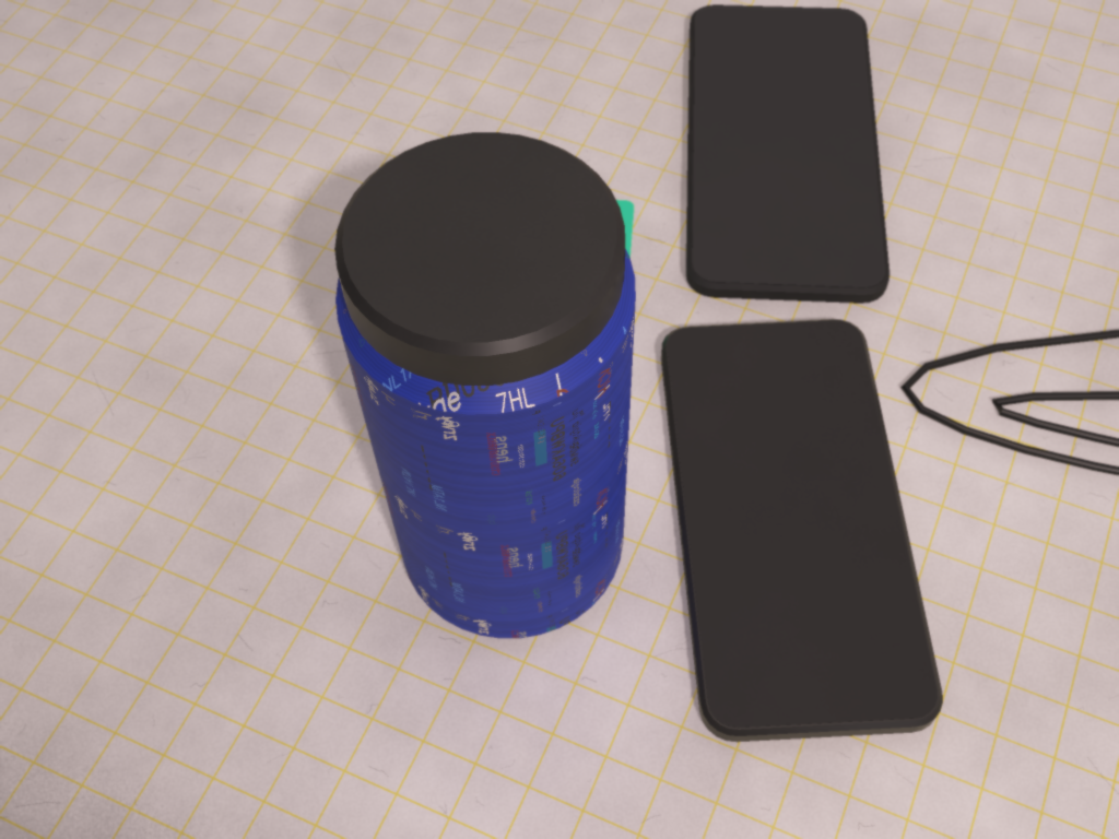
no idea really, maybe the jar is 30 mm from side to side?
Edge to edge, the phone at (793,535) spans 70 mm.
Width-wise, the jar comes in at 65 mm.
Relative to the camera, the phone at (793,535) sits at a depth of 400 mm.
